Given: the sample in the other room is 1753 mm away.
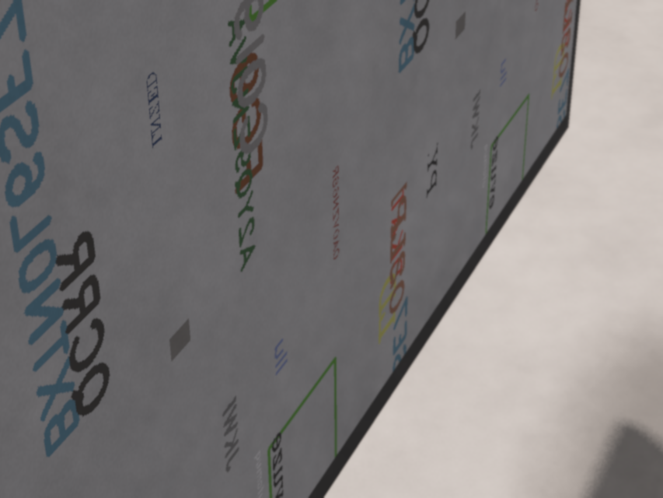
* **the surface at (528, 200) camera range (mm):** 847
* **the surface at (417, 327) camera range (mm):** 504
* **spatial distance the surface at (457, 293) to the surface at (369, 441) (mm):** 152
